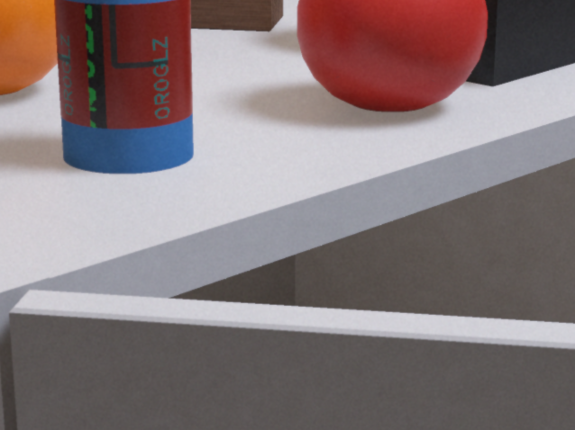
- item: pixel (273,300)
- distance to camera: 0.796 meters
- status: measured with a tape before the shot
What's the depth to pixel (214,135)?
0.466 meters
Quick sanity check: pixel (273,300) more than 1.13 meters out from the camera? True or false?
False
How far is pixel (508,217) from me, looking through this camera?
0.685 meters
